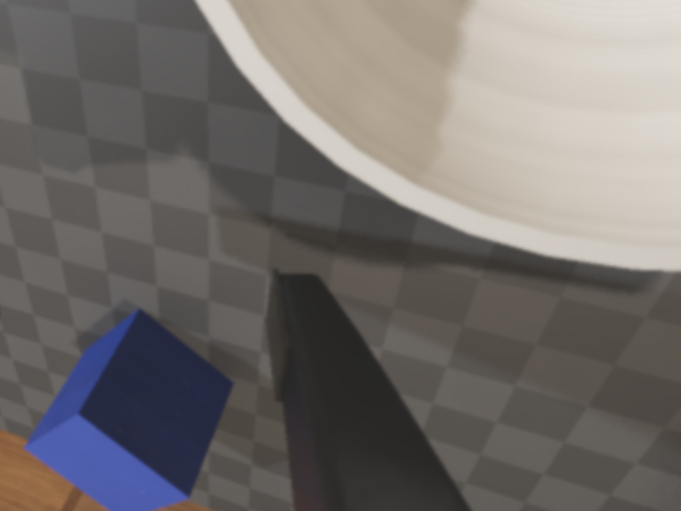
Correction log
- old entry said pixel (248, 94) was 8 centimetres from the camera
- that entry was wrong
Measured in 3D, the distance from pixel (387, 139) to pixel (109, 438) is 10 centimetres.
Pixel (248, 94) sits 10 centimetres from the camera.
